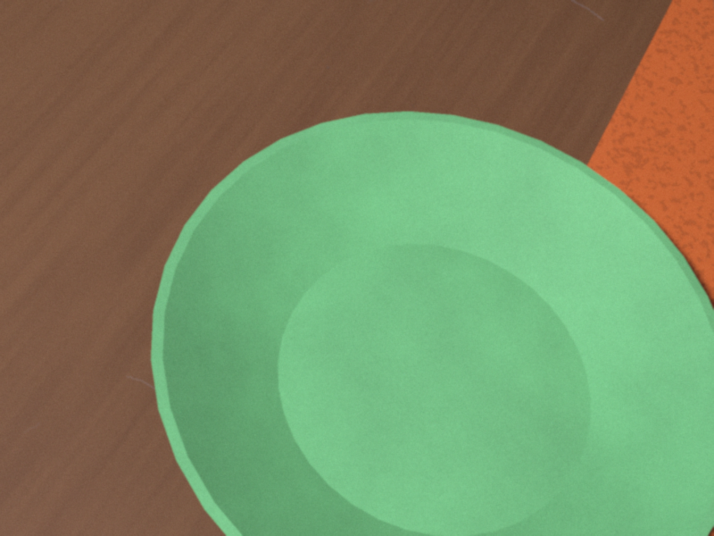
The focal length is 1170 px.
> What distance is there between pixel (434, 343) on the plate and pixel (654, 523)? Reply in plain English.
Roughly 8 centimetres in a straight line.
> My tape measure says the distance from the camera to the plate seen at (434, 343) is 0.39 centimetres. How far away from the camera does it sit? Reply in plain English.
I think there's been a mix-up: it looks like 34.7 centimetres, not 0.39 centimetres.
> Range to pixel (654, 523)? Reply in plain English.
Depth: 31.4 centimetres.
